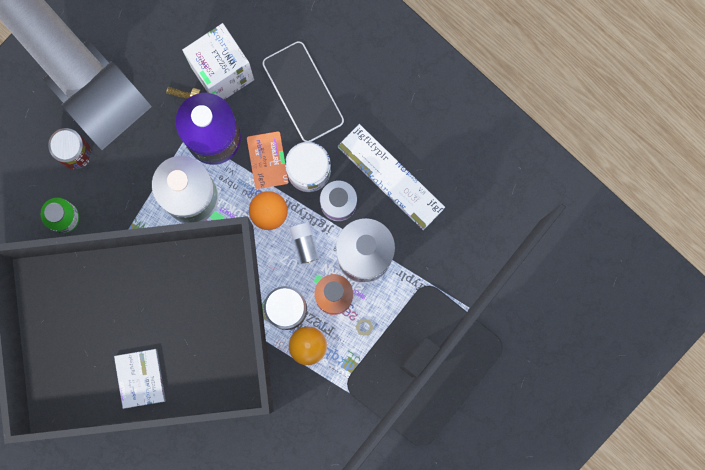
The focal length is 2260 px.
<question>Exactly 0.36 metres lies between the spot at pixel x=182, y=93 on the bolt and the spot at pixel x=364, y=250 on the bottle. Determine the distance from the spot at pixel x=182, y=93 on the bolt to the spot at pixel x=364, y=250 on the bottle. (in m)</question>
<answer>That's given as 0.36 metres.</answer>
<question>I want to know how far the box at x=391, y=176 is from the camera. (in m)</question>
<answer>The depth is 2.63 metres.</answer>
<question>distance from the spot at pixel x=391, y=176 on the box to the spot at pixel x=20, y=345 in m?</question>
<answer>Straight line: 0.47 metres.</answer>
